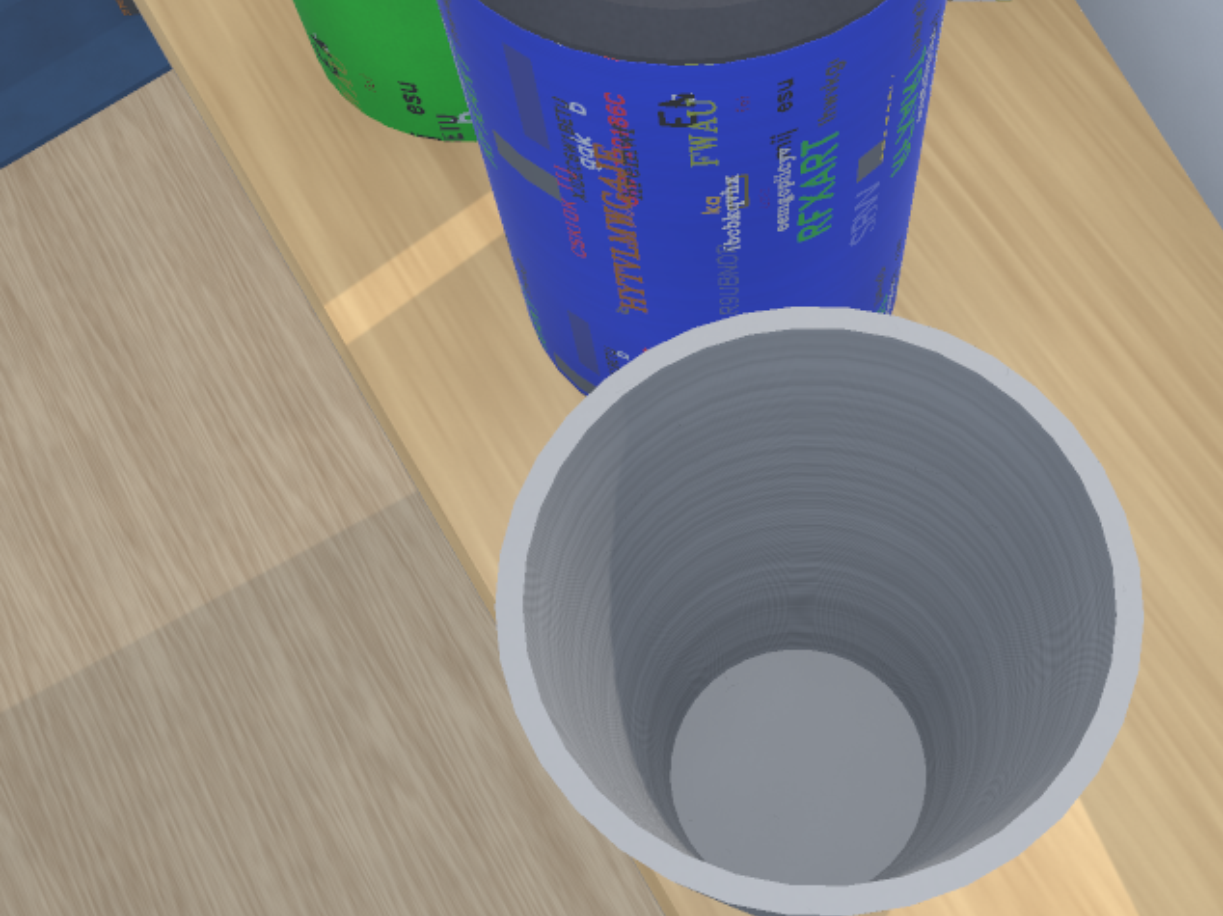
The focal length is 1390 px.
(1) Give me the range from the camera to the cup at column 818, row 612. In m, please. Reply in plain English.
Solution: It's 0.234m away.
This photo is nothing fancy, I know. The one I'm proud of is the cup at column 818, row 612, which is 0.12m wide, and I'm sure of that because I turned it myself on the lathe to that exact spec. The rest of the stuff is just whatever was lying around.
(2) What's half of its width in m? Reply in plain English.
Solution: That comes to 0.06m.
